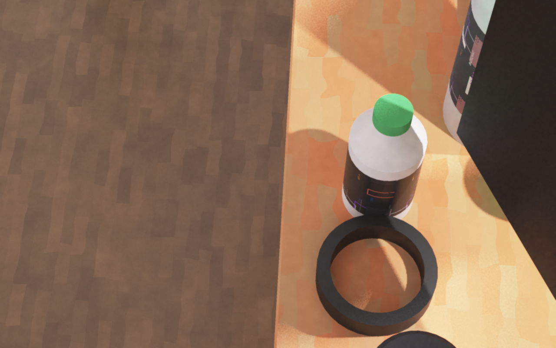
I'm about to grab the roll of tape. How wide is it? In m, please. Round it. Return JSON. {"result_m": 0.1}
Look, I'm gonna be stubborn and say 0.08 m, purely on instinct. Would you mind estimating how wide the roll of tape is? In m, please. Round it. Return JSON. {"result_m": 0.1}
